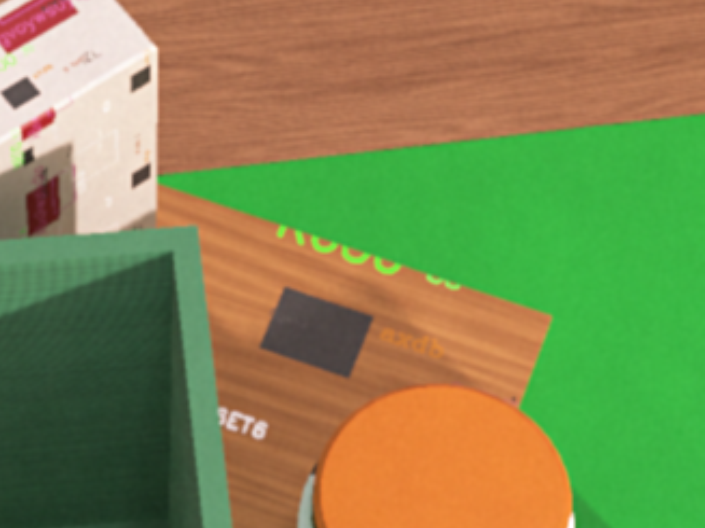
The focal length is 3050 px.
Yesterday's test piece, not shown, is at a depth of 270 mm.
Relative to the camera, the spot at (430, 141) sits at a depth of 2113 mm.
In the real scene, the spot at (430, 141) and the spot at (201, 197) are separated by 1119 mm, point to point.
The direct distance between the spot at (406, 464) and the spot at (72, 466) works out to 130 mm.
